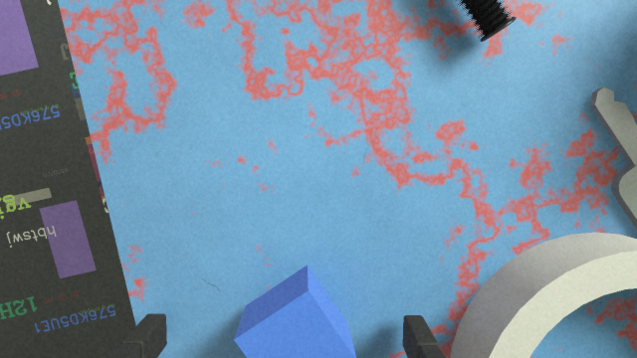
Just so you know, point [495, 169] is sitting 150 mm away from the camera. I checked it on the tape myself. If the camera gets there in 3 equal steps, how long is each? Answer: 50 mm
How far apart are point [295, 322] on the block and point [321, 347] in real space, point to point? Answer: 11 mm
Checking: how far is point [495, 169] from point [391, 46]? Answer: 54 mm
